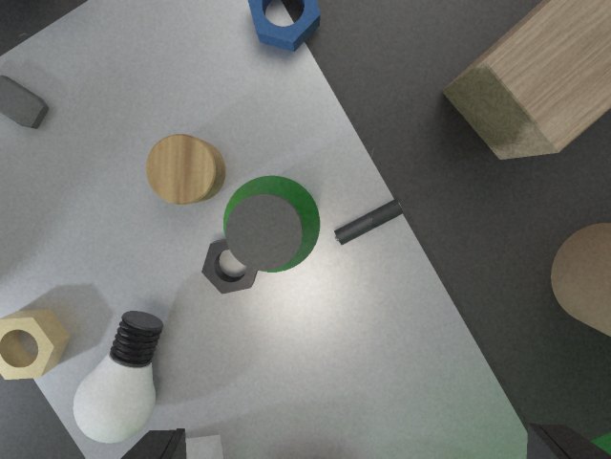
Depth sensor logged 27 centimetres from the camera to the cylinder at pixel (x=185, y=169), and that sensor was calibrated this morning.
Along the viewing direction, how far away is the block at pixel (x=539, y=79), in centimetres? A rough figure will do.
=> The block at pixel (x=539, y=79) has a depth from the camera of 23 centimetres.
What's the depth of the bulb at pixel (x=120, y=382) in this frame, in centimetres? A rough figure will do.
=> The bulb at pixel (x=120, y=382) has a depth from the camera of 28 centimetres.
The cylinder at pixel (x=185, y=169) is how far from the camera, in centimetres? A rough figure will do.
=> The camera is separated from the cylinder at pixel (x=185, y=169) by 27 centimetres.
